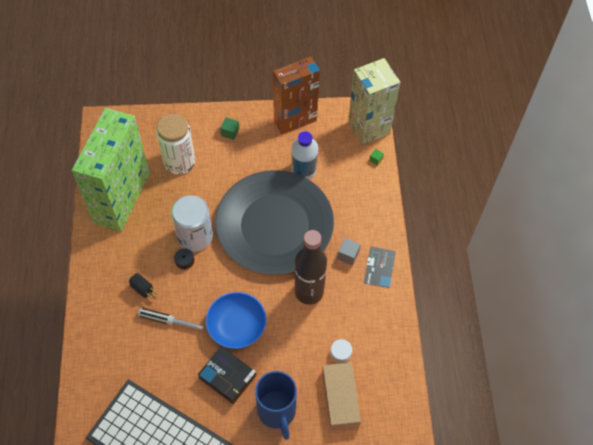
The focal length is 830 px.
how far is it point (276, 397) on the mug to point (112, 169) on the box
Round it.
0.5 m
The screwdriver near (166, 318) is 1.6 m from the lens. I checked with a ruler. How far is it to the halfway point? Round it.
0.8 m
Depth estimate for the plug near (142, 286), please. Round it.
1.6 m
